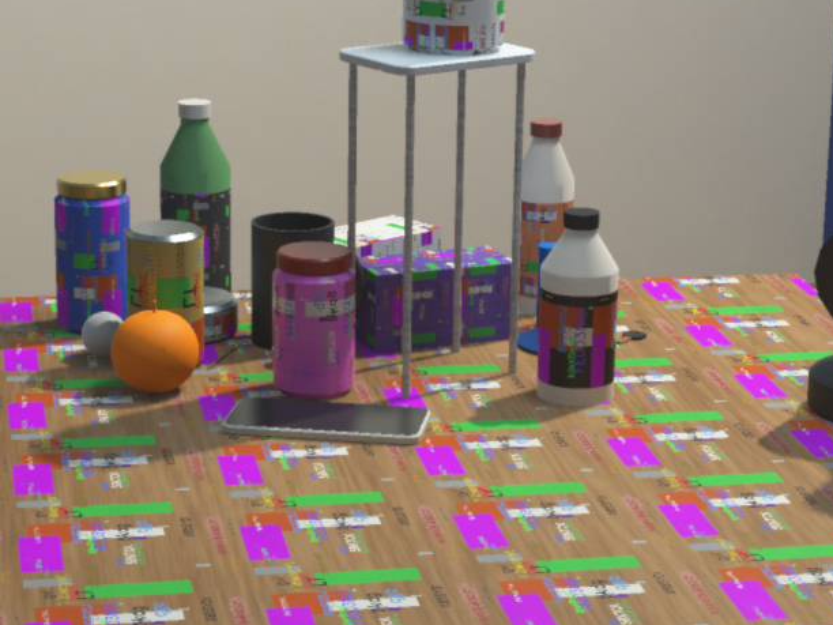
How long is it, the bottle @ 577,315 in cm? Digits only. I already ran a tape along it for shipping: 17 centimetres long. 17
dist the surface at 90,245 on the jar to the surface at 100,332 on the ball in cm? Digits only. 10
